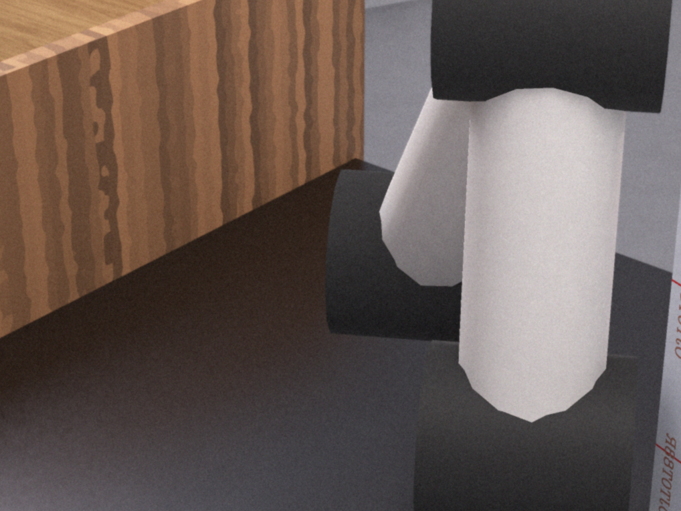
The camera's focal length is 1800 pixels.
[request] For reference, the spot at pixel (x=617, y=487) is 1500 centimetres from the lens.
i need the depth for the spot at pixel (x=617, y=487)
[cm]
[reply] It looks closer to 91 centimetres, so I'd double-check that 1500 centimetres.
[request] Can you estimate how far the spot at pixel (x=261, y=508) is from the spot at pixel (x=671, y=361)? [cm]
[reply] 33 centimetres
